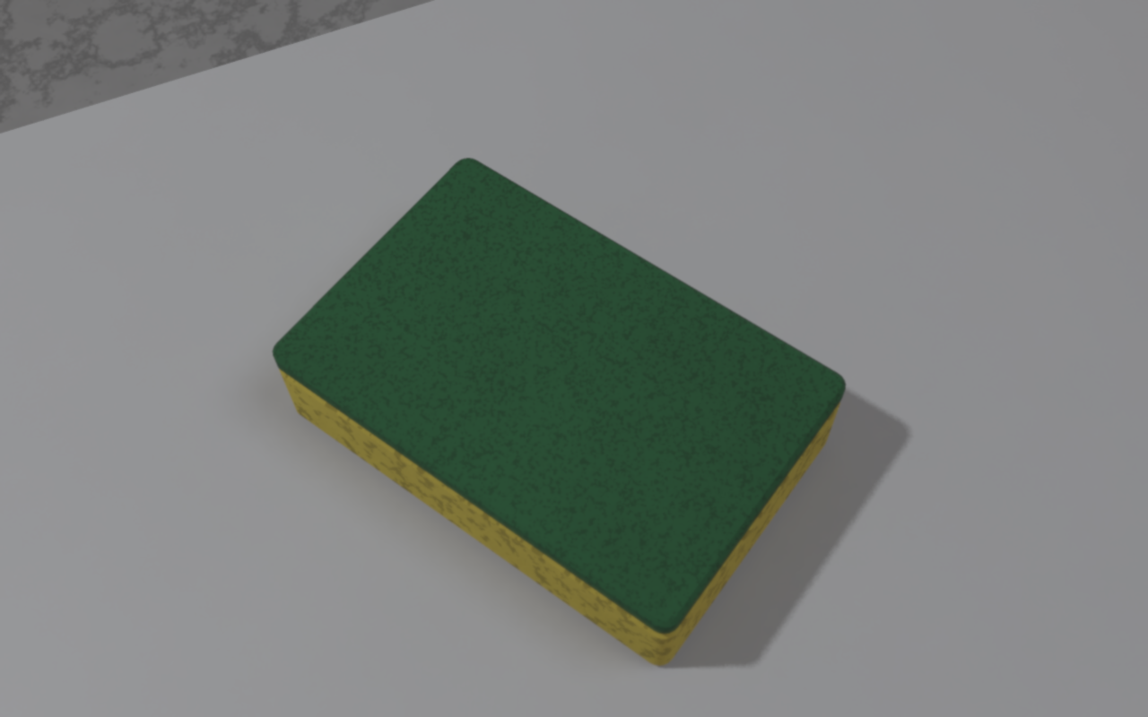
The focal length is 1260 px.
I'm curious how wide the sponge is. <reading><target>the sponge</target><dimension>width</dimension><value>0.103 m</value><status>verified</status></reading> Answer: 0.103 m
